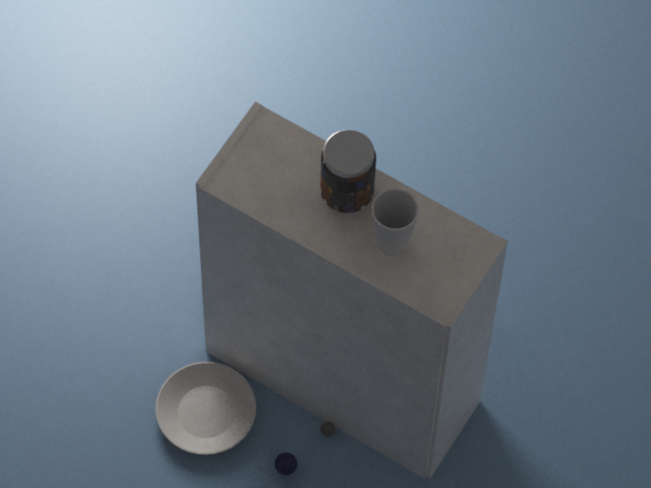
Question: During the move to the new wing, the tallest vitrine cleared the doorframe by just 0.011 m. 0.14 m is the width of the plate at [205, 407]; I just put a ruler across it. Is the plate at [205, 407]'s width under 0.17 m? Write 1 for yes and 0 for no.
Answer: 1

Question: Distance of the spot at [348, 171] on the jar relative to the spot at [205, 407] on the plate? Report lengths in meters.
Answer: about 0.64 m

